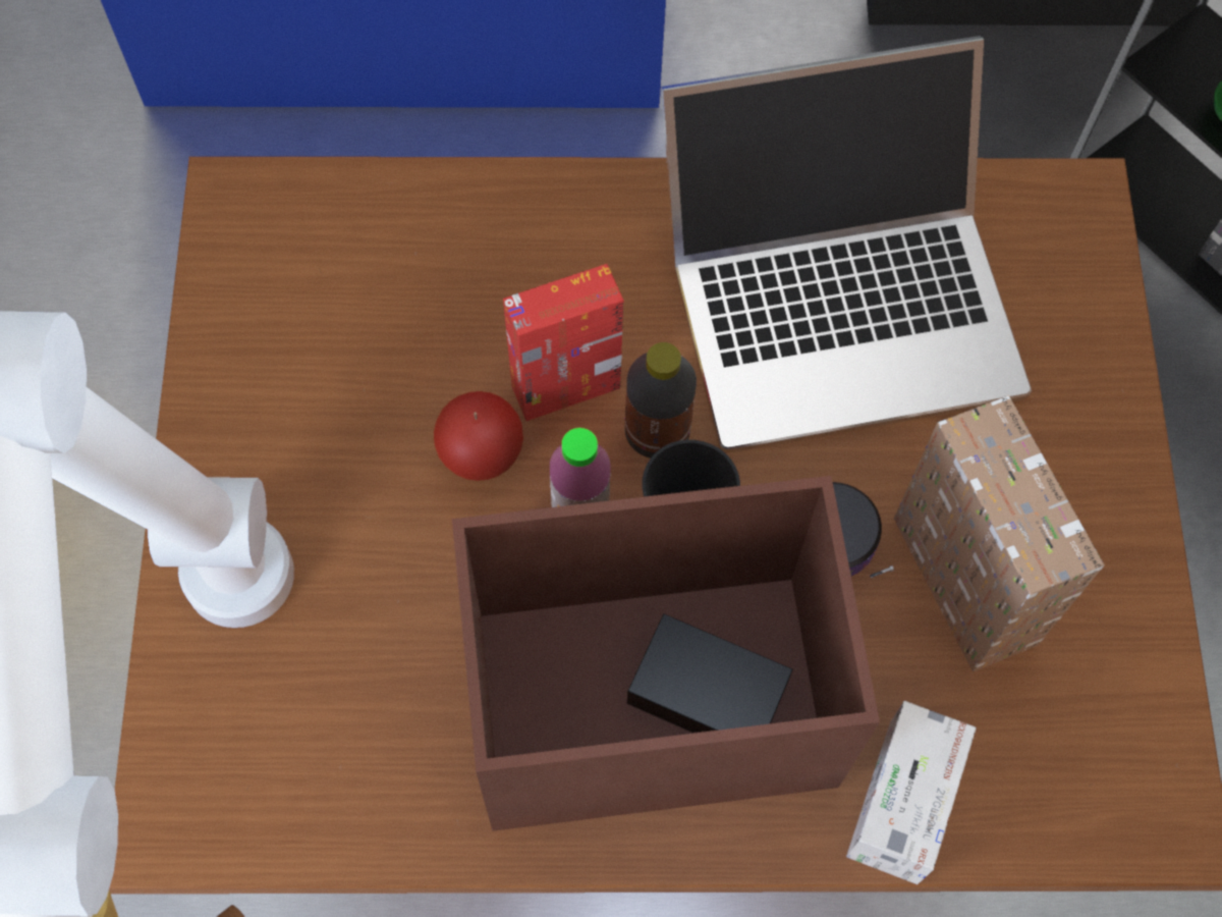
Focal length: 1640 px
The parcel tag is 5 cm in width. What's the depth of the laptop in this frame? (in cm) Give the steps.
Real size ≈ 30.4 cm
Endpoints: (676, 272), (976, 224)
Size in pixels = √((976 − 676)² + (272 − 224)²) = 304 px
Depth = focal length × real size / size in pixels = 1640 × 30.4 / 304 = 164.0 cm
